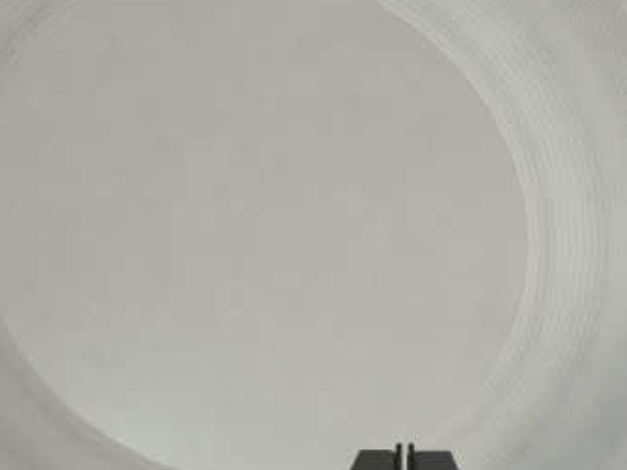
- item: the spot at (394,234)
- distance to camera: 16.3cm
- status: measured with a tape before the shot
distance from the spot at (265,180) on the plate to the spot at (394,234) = 3cm
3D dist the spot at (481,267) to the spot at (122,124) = 8.3cm
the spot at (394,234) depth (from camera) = 16.3cm
